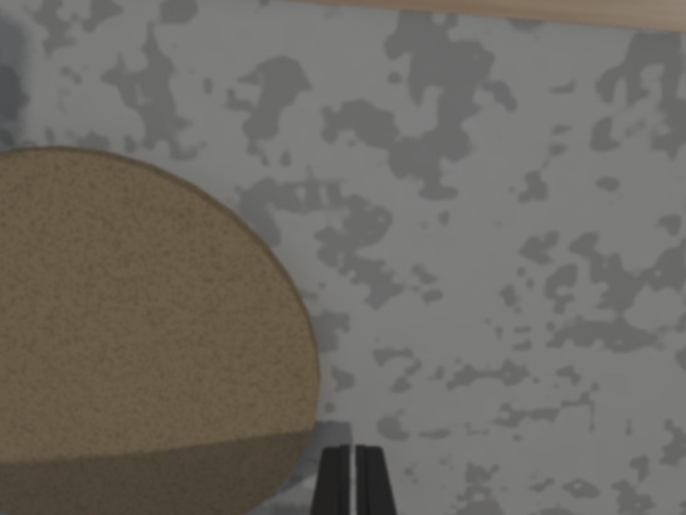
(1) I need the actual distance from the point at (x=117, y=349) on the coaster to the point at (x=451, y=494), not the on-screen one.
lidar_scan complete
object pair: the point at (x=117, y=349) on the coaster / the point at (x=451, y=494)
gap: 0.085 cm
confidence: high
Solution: That 0.085 cm doesn't fit this picture. I'd estimate 0.085 metres.
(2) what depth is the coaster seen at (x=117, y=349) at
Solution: 0.129 metres
